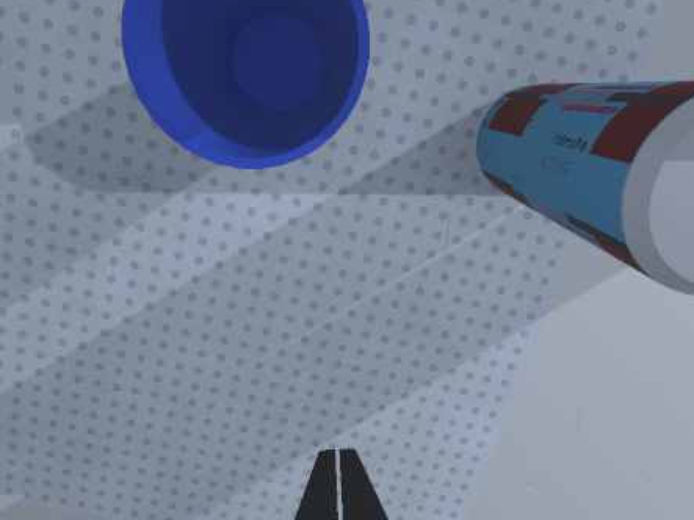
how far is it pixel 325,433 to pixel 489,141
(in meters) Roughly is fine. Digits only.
0.18
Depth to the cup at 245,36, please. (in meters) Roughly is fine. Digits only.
0.22
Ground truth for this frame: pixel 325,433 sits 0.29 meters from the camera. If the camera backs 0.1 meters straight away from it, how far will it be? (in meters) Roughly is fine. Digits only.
0.39
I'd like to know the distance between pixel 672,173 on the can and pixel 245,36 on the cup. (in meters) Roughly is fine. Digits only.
0.17
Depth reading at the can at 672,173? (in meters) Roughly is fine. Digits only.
0.12
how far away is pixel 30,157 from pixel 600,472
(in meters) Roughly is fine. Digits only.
0.35
